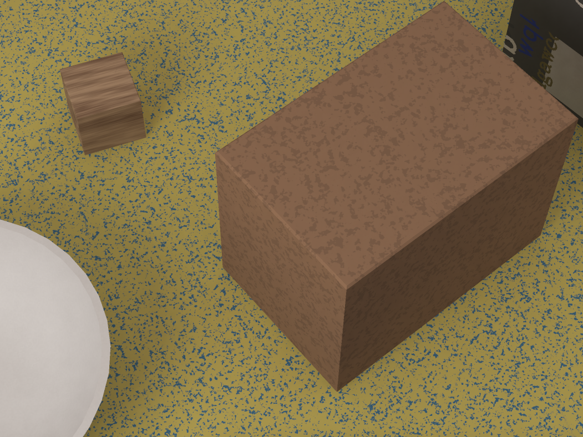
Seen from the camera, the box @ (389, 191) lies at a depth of 17.9 in.
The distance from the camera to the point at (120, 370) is 20 in.
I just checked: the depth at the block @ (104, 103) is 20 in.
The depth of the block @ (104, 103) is 20 in.
